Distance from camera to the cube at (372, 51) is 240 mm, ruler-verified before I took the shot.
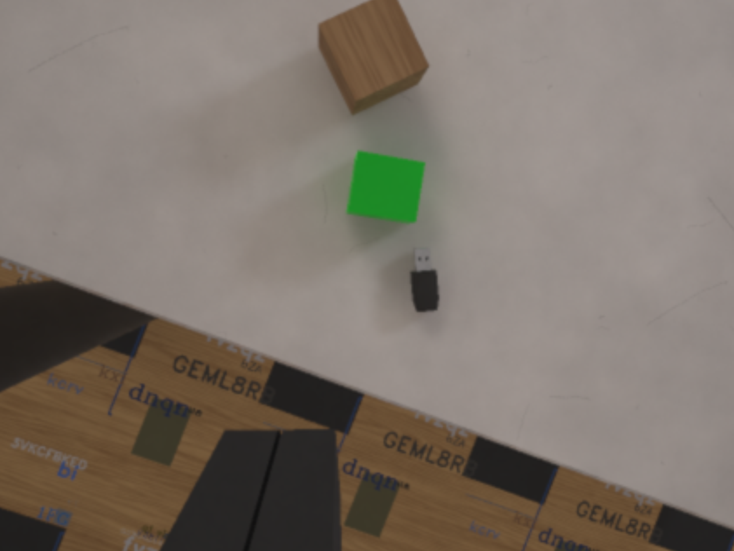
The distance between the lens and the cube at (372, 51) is 240 mm.
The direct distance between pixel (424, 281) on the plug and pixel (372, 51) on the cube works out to 85 mm.
